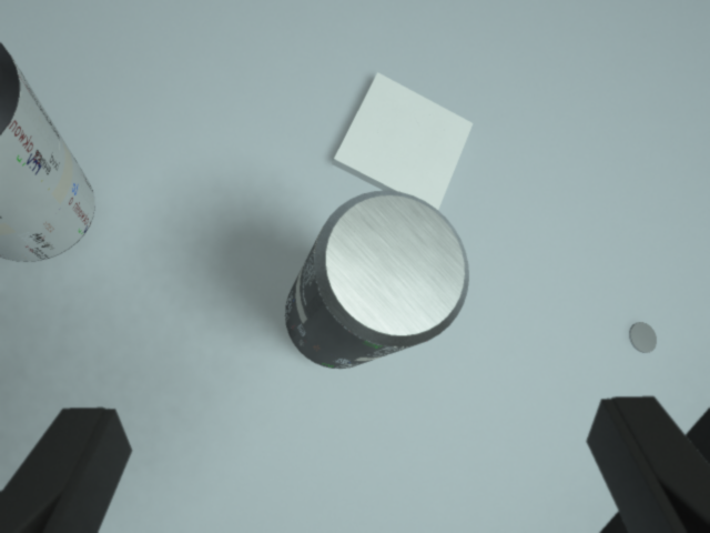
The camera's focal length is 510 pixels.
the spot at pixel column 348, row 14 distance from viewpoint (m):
0.38
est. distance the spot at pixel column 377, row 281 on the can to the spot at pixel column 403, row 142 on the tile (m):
0.18
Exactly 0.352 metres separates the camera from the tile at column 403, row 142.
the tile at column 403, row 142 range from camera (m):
0.352
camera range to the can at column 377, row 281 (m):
0.199
